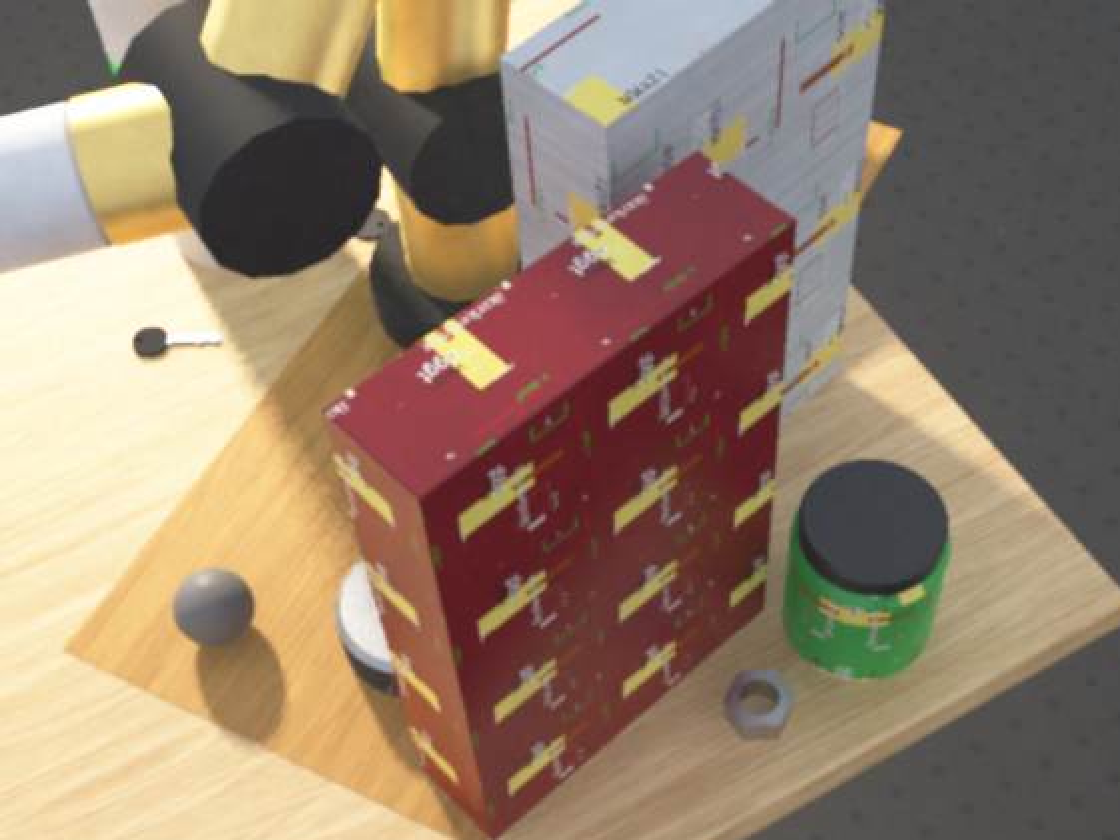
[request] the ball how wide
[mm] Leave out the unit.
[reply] 41
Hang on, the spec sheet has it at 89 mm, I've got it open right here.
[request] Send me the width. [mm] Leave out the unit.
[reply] 89
